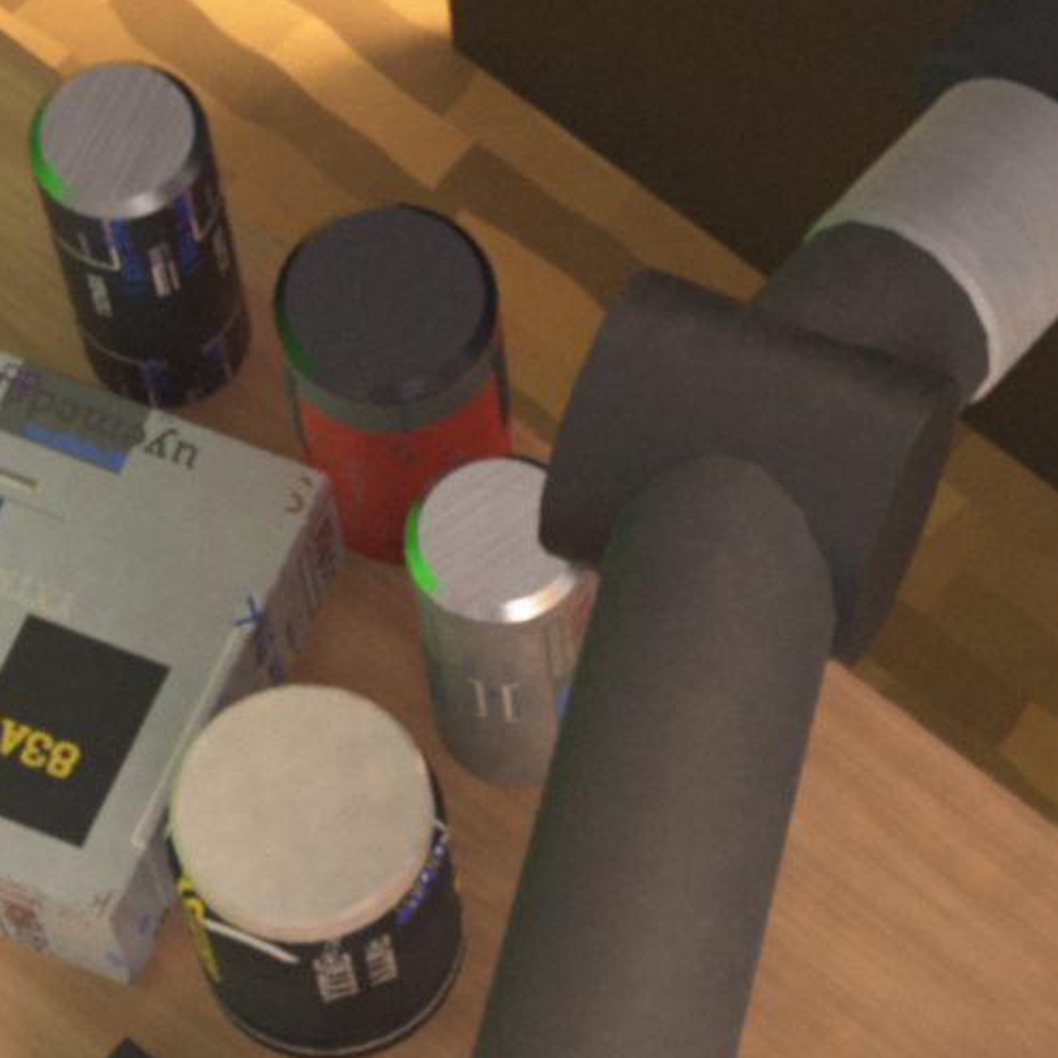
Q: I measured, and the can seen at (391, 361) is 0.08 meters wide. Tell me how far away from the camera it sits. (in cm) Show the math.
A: Actual size ≈ 8.0 cm (your figure)
Opposite edges: (290, 404), (503, 359)
Apparent size = √((503 - 290)² + (404 - 359)²) = 218 px
Focal length ≈ 4970 px
Depth = focal length · actual size / apparent size = 4970 · 8.0 / 218 = 182.4 cm
